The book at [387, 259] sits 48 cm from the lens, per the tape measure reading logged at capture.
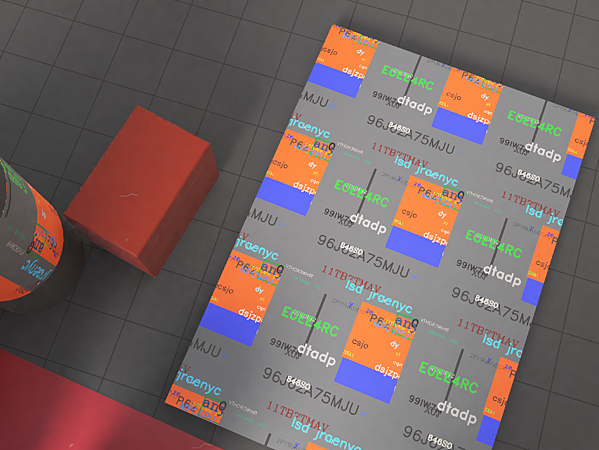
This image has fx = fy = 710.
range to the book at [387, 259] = 48 cm
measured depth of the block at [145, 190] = 44 cm
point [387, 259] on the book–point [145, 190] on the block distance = 16.7 cm
